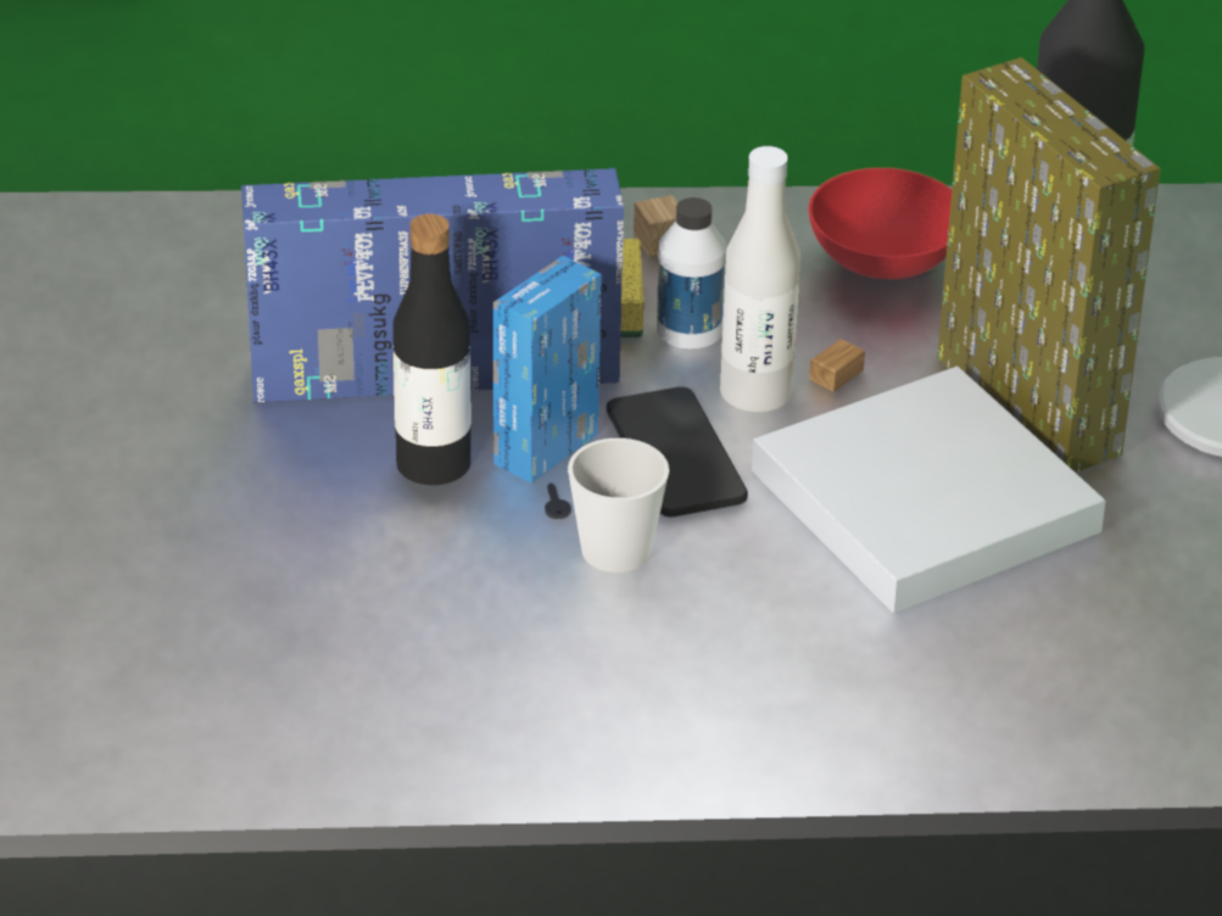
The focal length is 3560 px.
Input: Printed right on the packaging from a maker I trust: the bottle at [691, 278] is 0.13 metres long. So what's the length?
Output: 0.13 metres
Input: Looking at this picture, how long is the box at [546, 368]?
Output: 0.17 metres
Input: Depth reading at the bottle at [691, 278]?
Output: 2.92 metres
